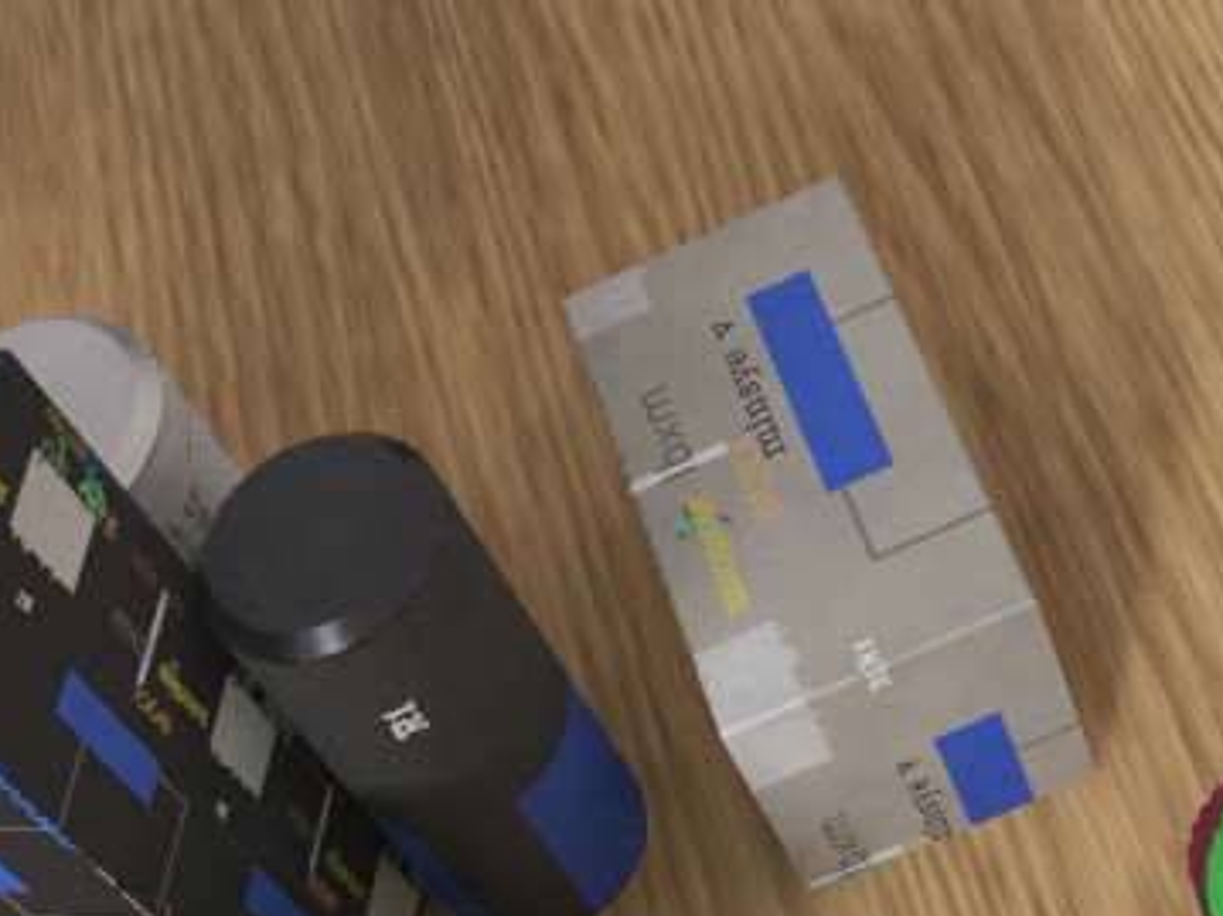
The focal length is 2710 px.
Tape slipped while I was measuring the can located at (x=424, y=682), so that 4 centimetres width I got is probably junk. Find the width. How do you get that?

Distance from the camera ≈ 55.0 cm
Opposite edges: (331, 766), (526, 611)
Apparent size = √((526 - 331)² + (766 - 611)²) = 249 px
Actual size = distance from the camera · apparent size / focal length = 55.0 · 249 / 2710 = 5.1 cm
